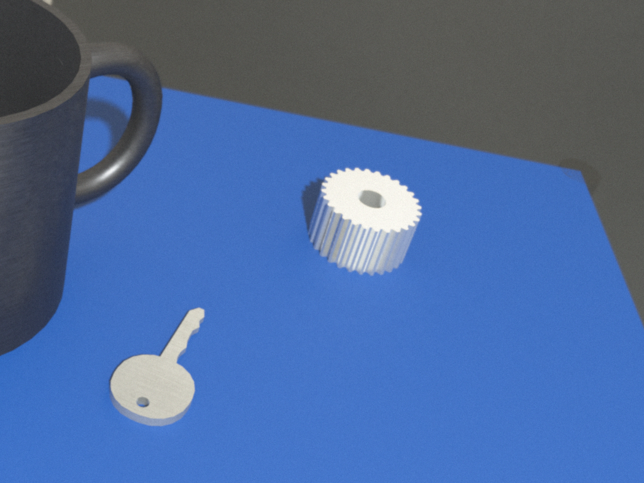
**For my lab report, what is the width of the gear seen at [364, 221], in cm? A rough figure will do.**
4 cm

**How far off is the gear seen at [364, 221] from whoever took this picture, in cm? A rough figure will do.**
35 cm

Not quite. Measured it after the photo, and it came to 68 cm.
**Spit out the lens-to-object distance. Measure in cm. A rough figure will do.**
68 cm

